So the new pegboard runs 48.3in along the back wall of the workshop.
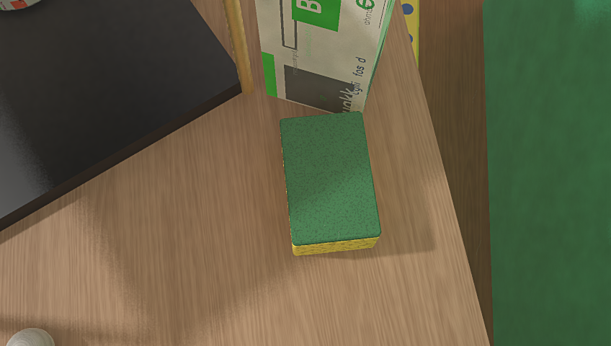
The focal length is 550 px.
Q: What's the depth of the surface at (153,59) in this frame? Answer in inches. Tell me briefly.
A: Looks like 16.2in.
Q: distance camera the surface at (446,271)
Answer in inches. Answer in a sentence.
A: The camera is 14.8in from the surface at (446,271).
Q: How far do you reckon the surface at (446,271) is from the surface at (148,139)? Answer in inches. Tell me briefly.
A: Straight line: 9.1in.
